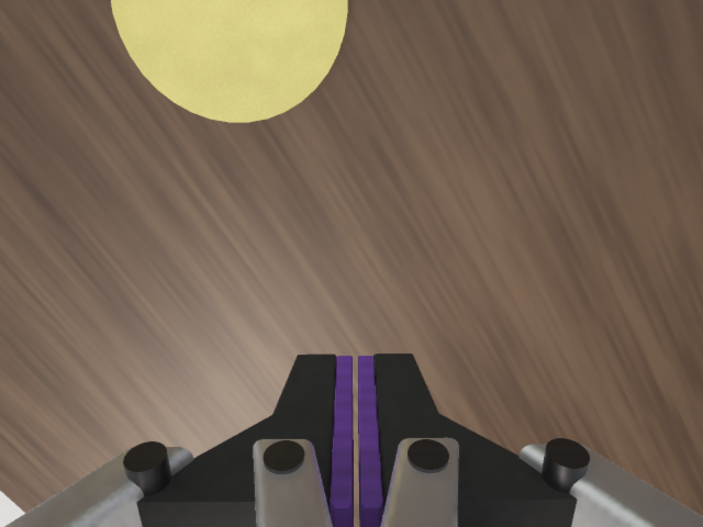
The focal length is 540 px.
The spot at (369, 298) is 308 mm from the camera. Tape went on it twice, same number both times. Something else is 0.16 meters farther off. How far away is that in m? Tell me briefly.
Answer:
Going by the figure you gave, it's 0.468 meters.
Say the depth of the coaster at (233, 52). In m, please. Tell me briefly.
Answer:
Along the camera's viewing axis, the coaster at (233, 52) is 0.253 meters out.
